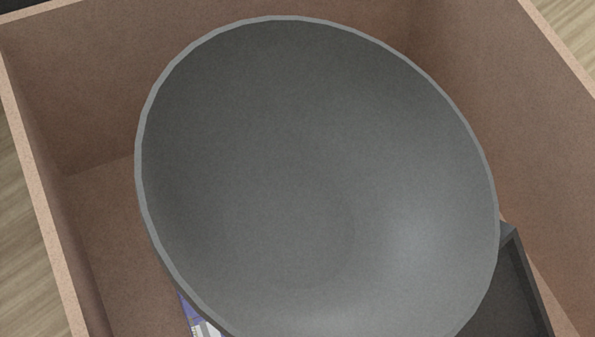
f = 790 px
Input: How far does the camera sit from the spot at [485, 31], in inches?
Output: 20.2 inches.
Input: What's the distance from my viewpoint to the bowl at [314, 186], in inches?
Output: 17.6 inches.
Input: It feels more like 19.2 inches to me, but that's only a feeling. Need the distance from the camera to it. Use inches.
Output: 17.6 inches.
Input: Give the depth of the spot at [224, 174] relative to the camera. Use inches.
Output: 16.9 inches.
